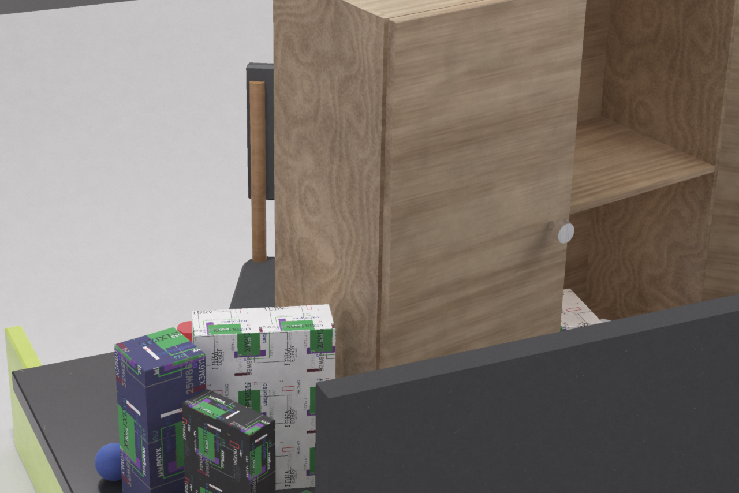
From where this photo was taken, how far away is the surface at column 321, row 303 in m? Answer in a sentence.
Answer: In camera coordinates, the surface at column 321, row 303 has a depth of 1.82 metres.
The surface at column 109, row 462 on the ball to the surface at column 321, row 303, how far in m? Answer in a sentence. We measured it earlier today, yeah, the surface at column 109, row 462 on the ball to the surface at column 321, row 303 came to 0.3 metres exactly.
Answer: Taking depth into account, the surface at column 109, row 462 on the ball and the surface at column 321, row 303 are 0.3 metres apart.
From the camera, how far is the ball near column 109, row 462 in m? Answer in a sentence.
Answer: The ball near column 109, row 462 has a depth from the camera of 1.81 metres.
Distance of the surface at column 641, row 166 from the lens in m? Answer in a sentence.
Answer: The distance between the lens and the surface at column 641, row 166 is 1.99 metres.
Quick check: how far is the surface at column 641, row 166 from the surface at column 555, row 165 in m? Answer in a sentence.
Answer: Taking depth into account, the surface at column 641, row 166 and the surface at column 555, row 165 are 0.22 metres apart.
